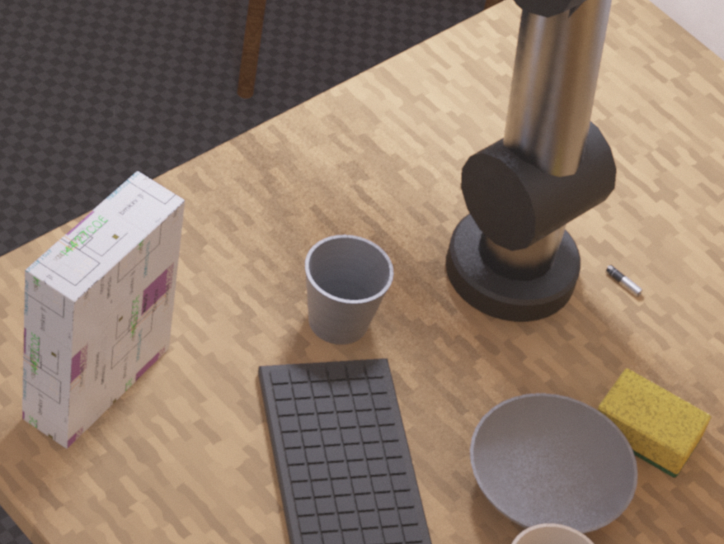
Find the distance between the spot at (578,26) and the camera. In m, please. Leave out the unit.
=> 1.8
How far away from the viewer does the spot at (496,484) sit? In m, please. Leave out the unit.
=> 1.9
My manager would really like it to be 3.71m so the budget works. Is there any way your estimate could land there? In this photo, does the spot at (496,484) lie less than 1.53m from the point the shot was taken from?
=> nope
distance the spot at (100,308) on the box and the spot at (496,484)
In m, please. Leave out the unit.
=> 0.42
